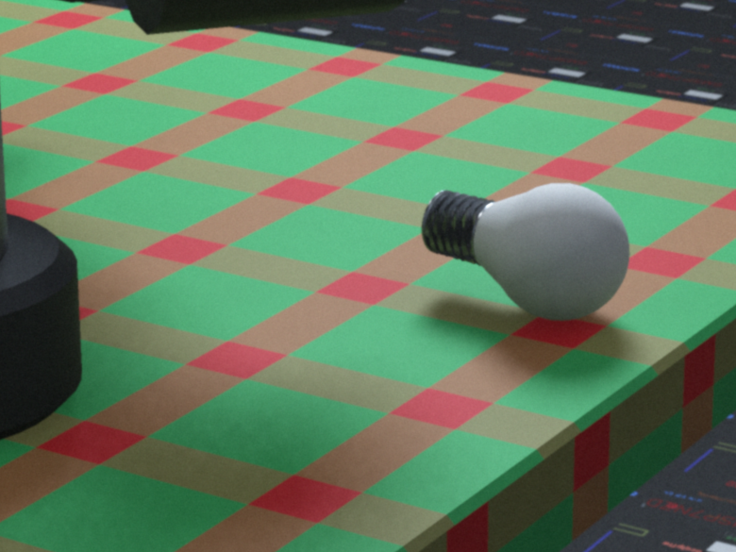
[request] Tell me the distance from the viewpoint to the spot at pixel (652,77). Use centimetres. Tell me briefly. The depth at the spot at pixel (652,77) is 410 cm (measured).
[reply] From what you told me, 410 cm.
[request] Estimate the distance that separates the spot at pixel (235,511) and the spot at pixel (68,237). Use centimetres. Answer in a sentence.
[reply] It comes to 20.9 cm.
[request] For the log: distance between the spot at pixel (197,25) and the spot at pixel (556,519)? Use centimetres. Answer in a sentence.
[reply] It comes to 17.1 cm.
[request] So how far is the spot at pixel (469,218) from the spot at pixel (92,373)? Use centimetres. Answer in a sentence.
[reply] I get 12.1 cm.
